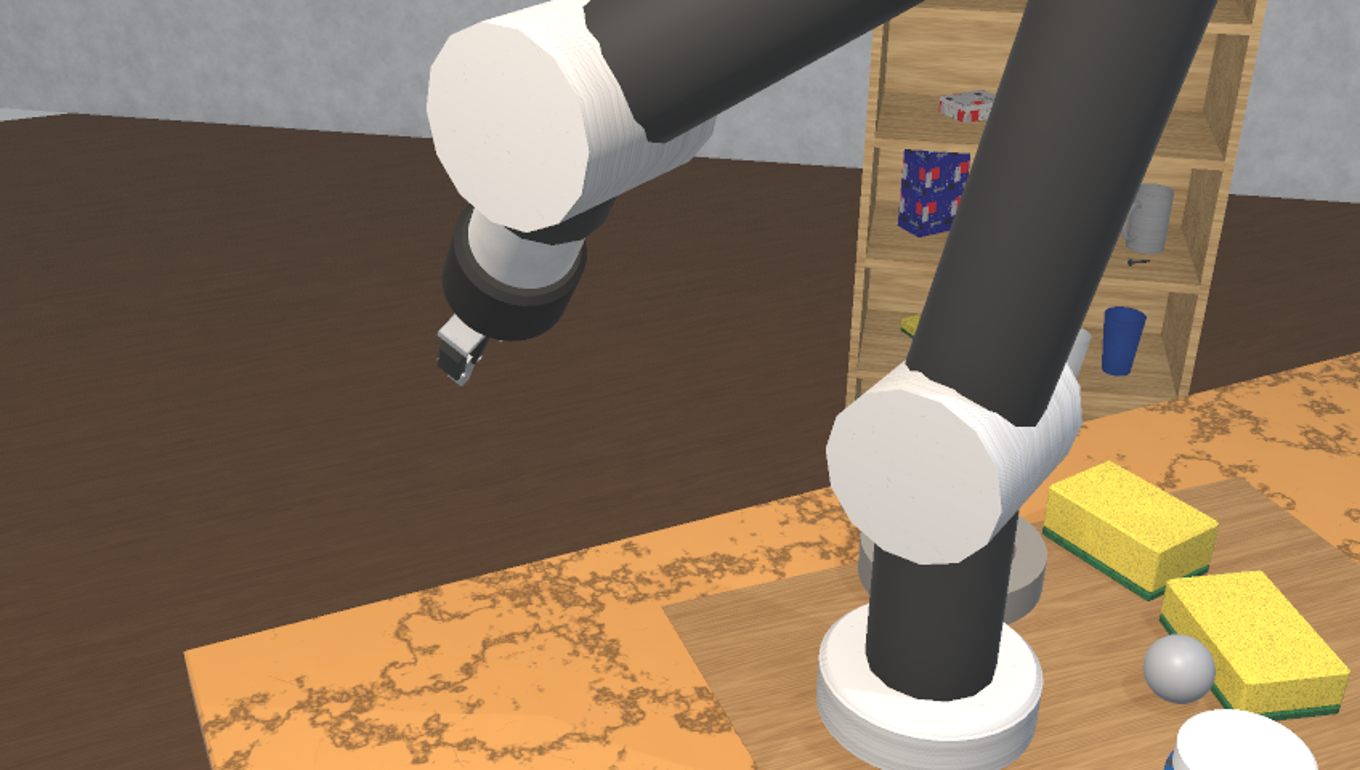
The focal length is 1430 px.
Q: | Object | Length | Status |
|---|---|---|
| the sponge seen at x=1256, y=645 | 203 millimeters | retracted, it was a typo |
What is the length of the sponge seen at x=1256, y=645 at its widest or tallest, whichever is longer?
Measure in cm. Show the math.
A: Depth ≈ 80.4 cm
Endpoints: (1189, 578), (1311, 716)
Span in the image = √((1311 − 1189)² + (716 − 578)²) = 184 px
True span = depth × span in the image ÷ focal length = 80.4 × 184 ÷ 1430 = 10.3 cm
